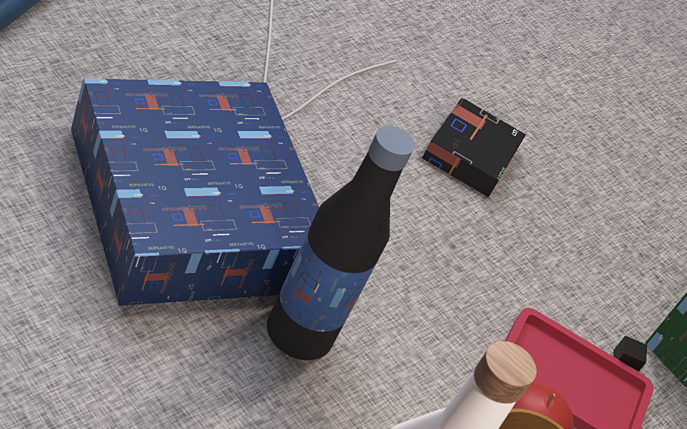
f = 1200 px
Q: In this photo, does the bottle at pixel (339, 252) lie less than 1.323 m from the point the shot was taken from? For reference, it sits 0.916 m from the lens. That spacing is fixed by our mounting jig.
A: Yes.
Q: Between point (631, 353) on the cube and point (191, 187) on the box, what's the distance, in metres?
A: 0.433 m.
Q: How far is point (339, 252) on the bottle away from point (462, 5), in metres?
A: 0.638 m.
